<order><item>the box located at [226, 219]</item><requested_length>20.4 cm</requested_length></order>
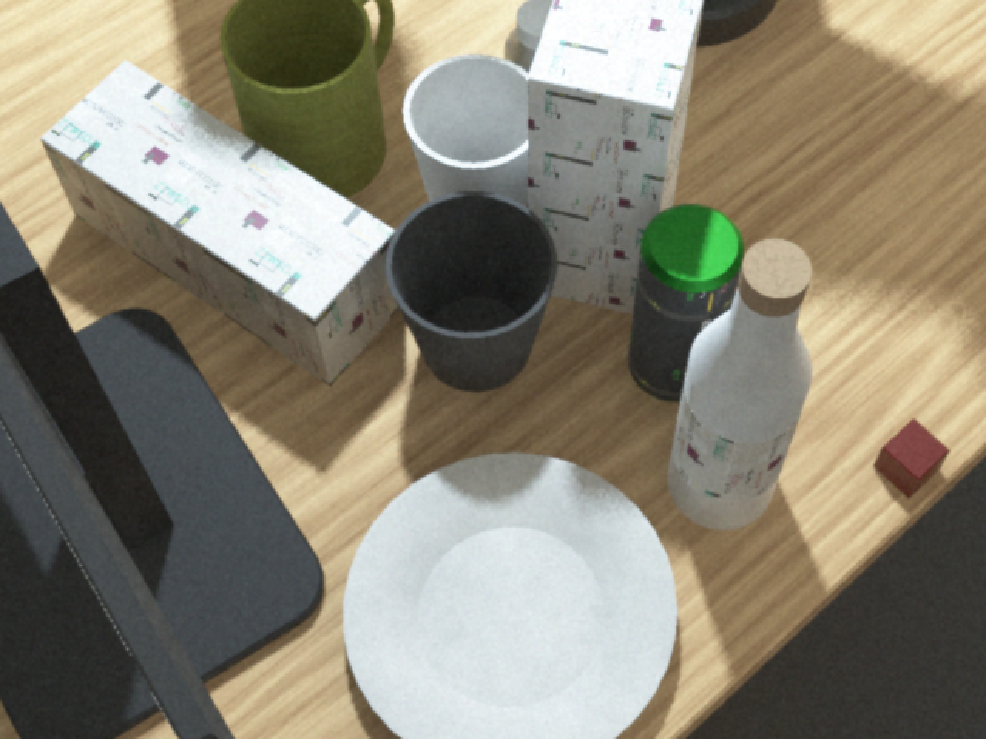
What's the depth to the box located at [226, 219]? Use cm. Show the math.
True size ≈ 21.3 cm
Edge pixels: (68, 112), (384, 323)
Apparent size = √((384 − 68)² + (323 − 112)²) = 380 px
Focal length ≈ 1580 px
Distance = focal length × true size / apparent size = 1580 × 21.3 / 380 = 88.6 cm
